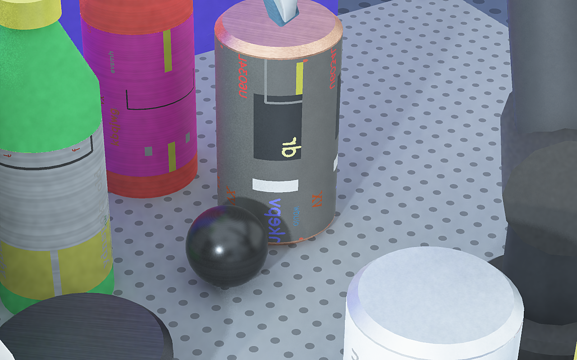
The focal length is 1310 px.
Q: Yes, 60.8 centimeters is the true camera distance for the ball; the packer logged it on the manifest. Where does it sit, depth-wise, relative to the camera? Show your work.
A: Distance ≈ 60.8 cm, as given
No estimate is needed, so the answer is 60.8 cm.
